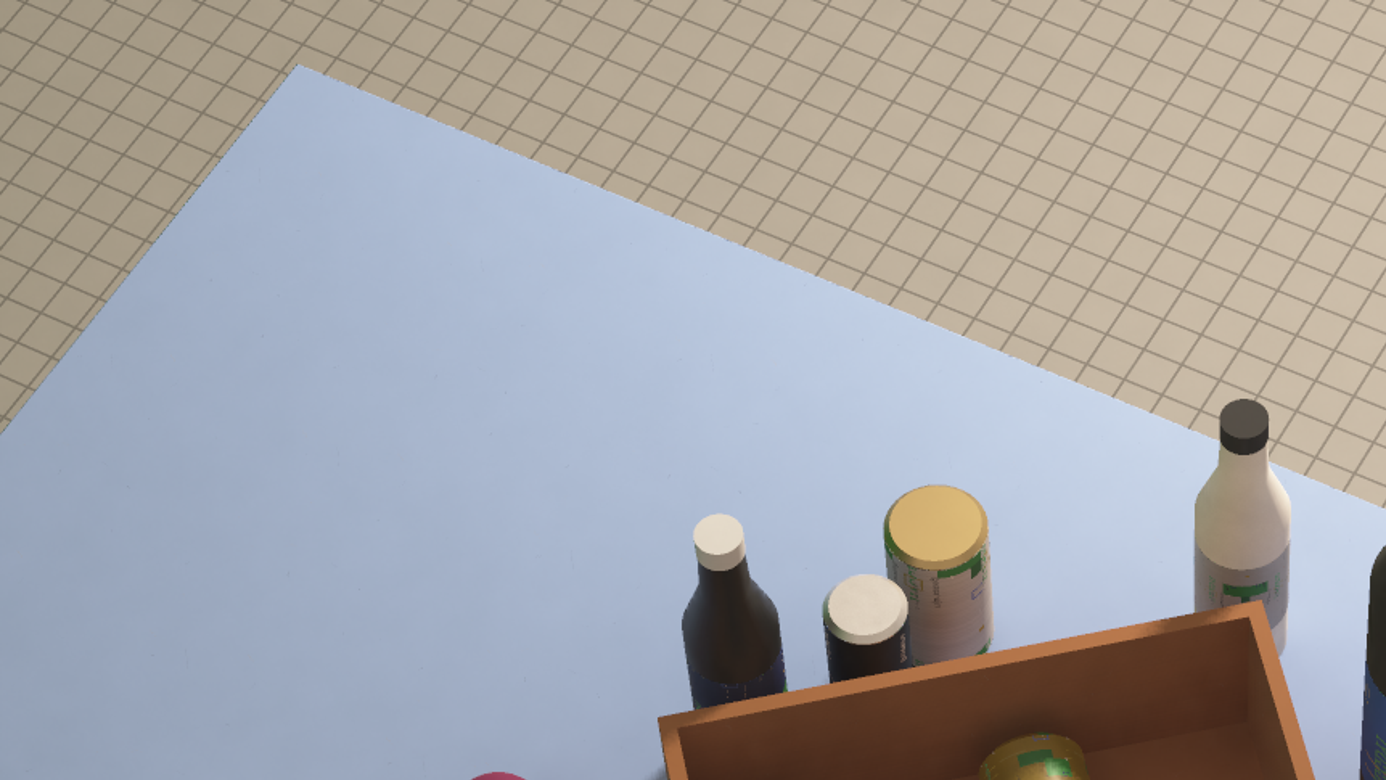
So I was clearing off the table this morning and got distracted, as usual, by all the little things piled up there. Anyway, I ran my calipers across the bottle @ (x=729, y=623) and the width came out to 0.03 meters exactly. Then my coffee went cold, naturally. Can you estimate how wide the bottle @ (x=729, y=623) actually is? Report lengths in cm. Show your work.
Actual size = 3.0 cm (your figure)
Answer: 3.0 cm
